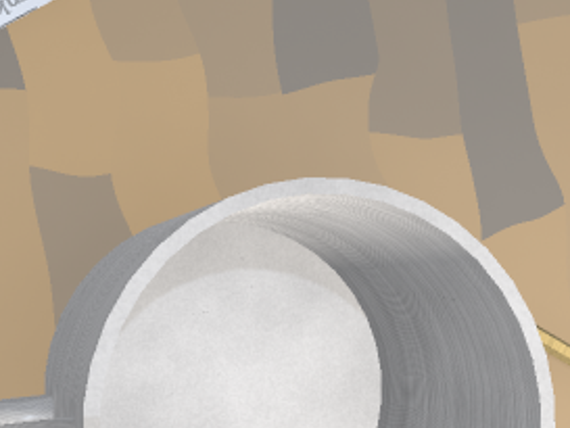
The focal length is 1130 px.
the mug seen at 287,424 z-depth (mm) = 294
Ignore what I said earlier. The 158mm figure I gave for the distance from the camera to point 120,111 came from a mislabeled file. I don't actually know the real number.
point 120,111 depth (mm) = 291
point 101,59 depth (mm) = 291
